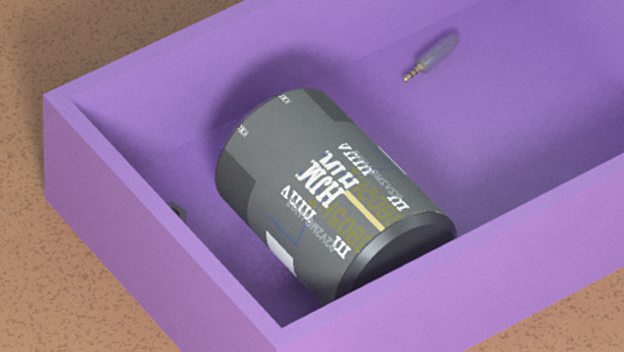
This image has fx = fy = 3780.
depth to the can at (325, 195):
1.83 m.
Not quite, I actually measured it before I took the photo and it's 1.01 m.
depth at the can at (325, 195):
1.01 m.
